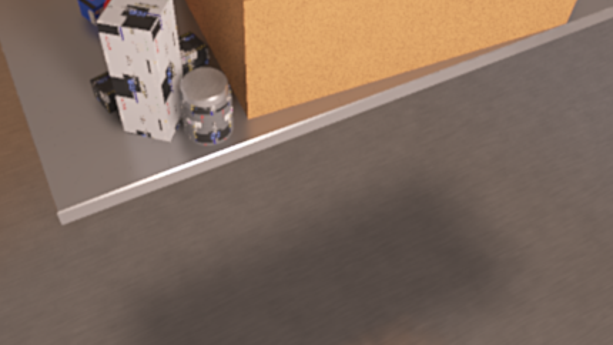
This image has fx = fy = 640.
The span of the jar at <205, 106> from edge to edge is 0.071 meters.
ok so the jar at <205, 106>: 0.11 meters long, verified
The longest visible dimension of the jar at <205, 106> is 0.11 meters.
